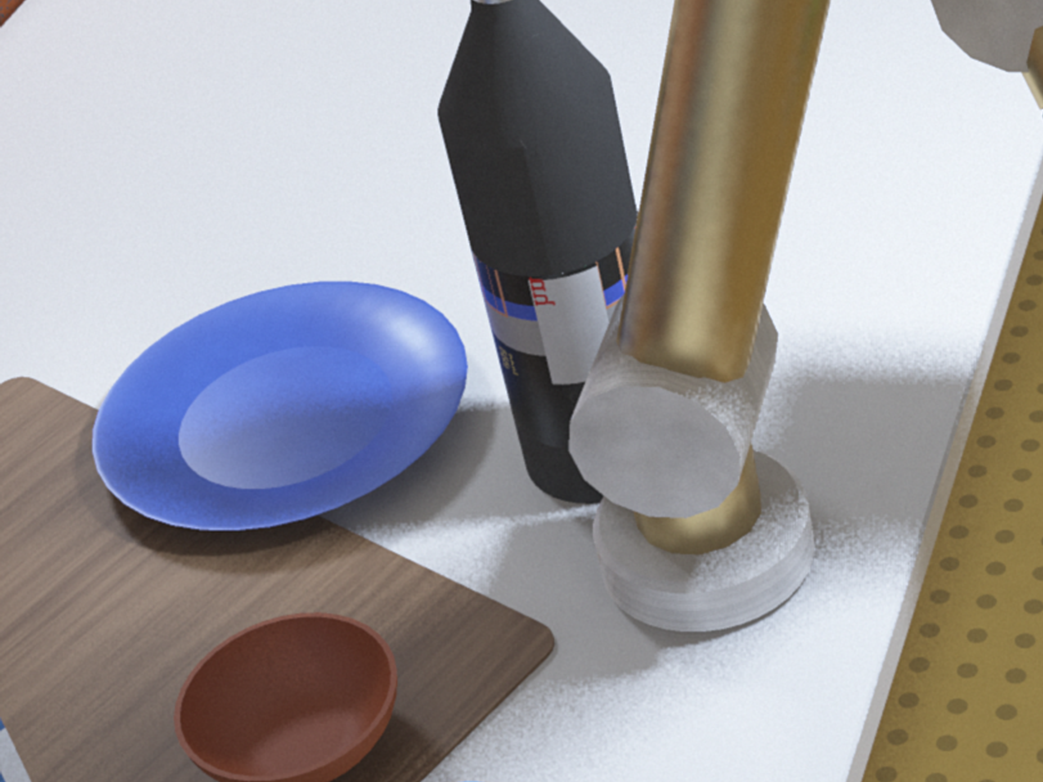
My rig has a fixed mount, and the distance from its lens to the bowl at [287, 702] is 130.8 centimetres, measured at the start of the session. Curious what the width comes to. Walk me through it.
Depth = 130.8 cm, as given
Edge pixels: (188, 754), (391, 652)
Apparent size = sqrt((391 - 188)^2 + (754 - 652)^2) = 227 px
Focal length: about 2410 px
Real size = depth * apparent size / focal length = 130.8 * 227 / 2410 = 12.3 cm
